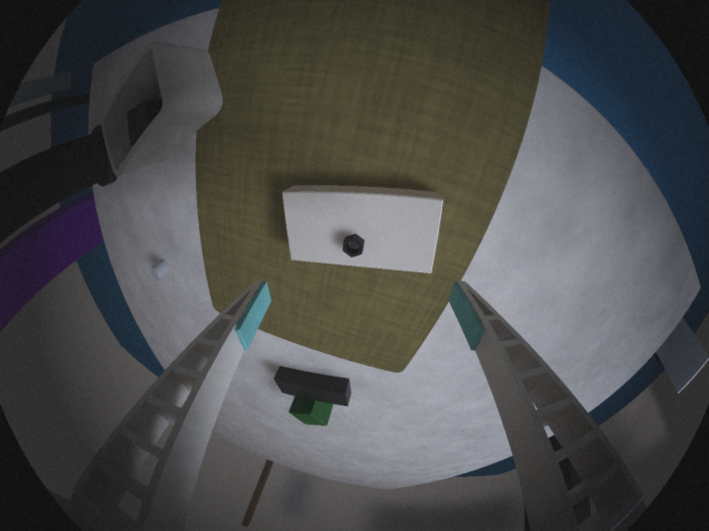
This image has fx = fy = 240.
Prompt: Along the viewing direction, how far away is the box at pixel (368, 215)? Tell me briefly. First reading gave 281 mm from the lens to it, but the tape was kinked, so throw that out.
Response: Measured from the camera, the box at pixel (368, 215) is 145 mm away.

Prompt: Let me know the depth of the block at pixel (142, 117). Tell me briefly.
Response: The z-distance from the camera to the block at pixel (142, 117) is 111 mm.

